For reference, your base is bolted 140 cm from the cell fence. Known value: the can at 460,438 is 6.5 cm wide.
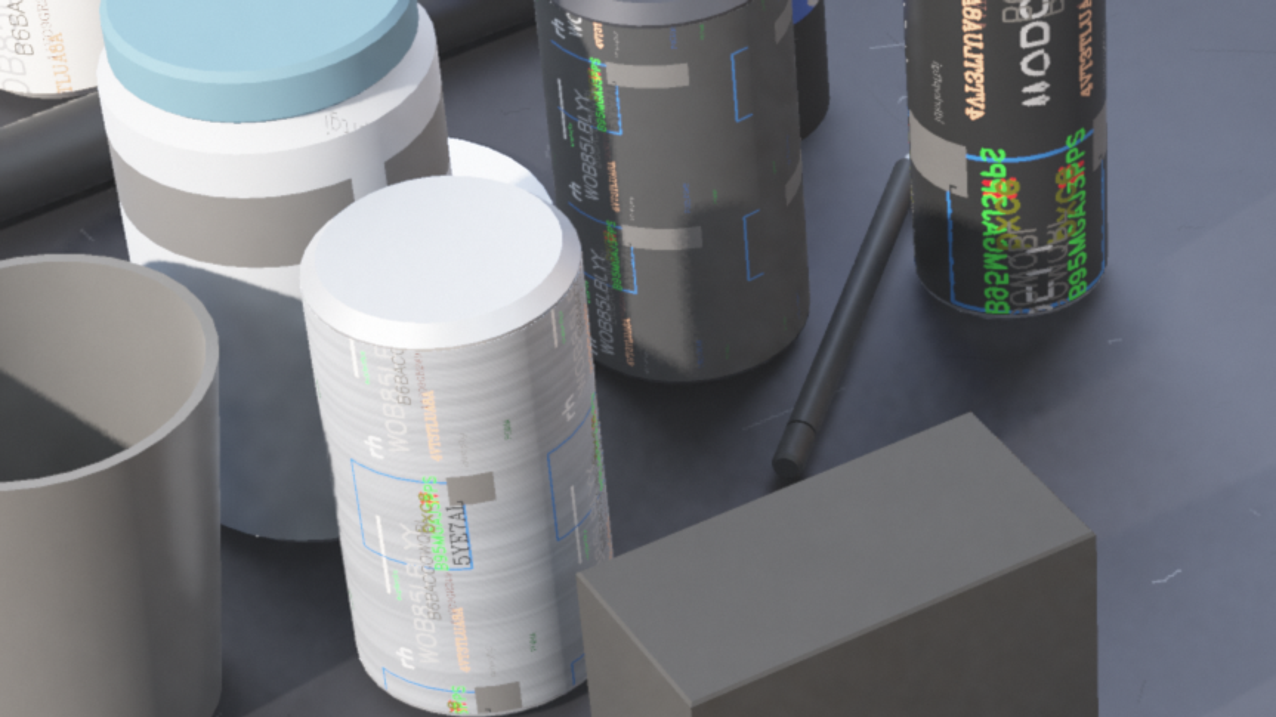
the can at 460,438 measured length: 13.3 cm.
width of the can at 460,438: 6.5 cm.
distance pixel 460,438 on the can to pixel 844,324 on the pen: 18.9 cm.
